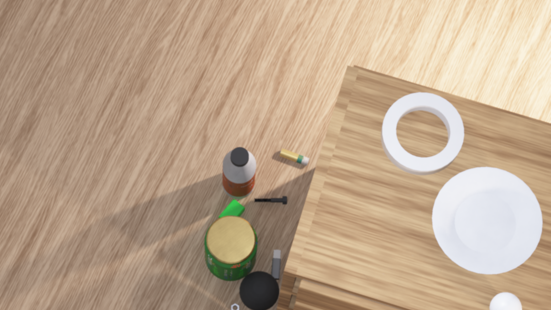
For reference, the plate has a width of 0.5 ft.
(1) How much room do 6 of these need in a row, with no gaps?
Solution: Going by the figure you gave, it's 3 ft.
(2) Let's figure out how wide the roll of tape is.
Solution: 0.4 ft
